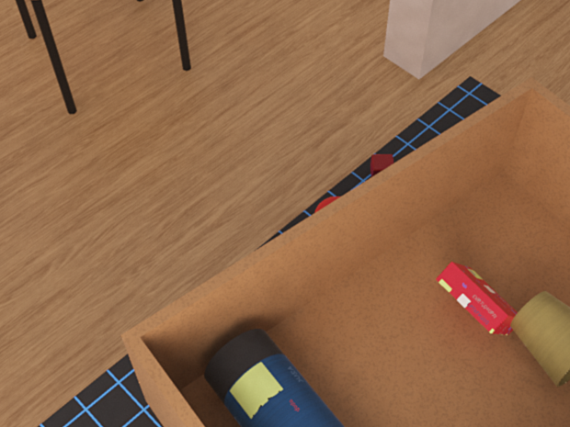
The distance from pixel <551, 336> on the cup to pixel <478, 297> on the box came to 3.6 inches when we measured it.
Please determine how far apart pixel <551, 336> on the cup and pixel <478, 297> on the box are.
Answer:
3.6 inches
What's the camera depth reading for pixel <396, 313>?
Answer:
40.3 inches
